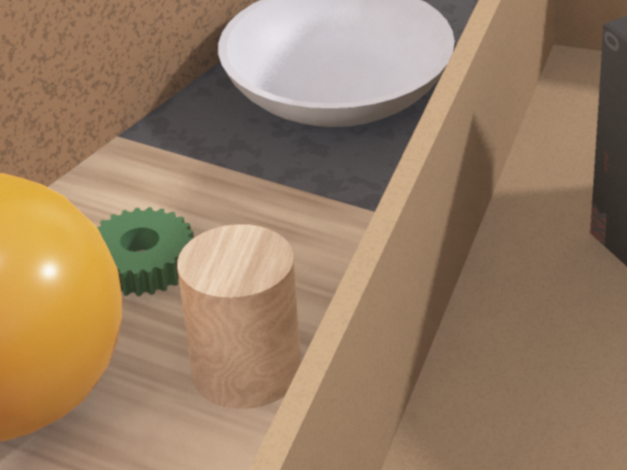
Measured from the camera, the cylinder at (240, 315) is 47.5 centimetres away.
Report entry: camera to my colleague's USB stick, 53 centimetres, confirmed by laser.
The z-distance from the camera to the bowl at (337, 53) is 64.3 centimetres.
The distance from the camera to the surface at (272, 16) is 64.2 centimetres.
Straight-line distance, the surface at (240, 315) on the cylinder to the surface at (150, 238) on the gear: 8.9 centimetres.
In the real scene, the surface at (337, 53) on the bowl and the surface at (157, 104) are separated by 7.2 centimetres, point to point.
